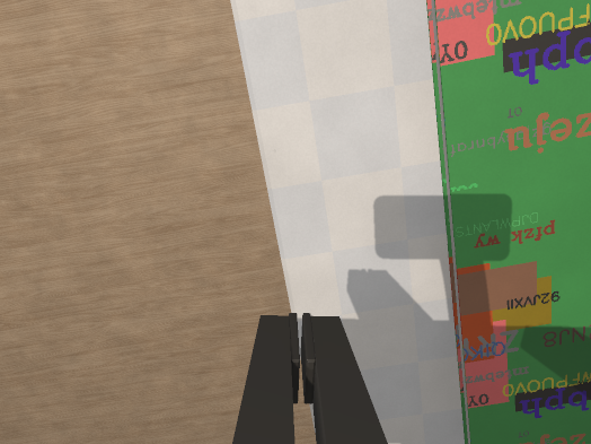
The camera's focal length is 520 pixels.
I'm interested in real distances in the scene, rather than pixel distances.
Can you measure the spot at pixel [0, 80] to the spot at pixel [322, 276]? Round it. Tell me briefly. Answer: roughly 1.01 m
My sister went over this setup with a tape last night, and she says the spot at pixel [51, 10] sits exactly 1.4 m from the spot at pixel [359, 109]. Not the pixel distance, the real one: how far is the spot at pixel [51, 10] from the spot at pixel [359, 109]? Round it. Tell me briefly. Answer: Straight line: 1.4 m.
